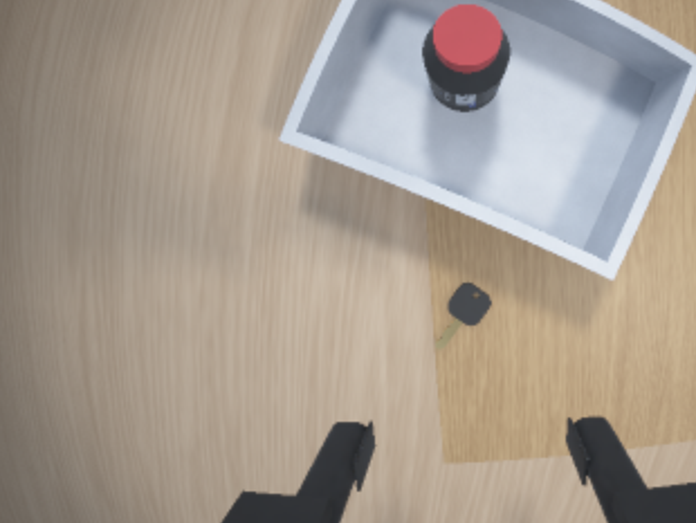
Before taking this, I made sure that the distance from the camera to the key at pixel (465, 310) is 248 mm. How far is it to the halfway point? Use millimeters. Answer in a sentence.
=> It works out to 124 mm.
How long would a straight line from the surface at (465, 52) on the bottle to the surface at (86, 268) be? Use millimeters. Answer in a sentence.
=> From the surface at (465, 52) on the bottle to the surface at (86, 268) it is 279 mm.
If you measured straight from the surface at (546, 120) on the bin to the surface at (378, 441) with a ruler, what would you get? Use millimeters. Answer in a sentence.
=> Taking depth into account, the surface at (546, 120) on the bin and the surface at (378, 441) are 208 mm apart.
